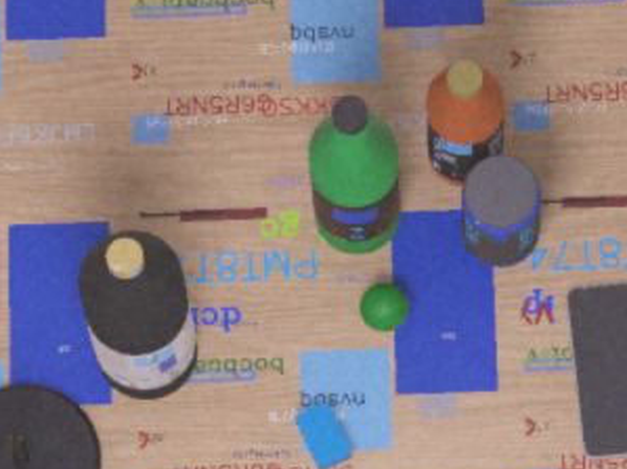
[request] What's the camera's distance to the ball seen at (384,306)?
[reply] 4.52 meters
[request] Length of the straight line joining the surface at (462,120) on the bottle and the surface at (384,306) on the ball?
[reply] 0.19 meters
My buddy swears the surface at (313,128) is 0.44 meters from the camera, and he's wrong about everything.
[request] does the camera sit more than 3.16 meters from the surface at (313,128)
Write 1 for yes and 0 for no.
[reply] 1
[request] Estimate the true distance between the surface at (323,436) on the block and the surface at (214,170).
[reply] 0.27 meters
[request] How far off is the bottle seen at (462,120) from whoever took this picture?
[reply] 4.43 meters
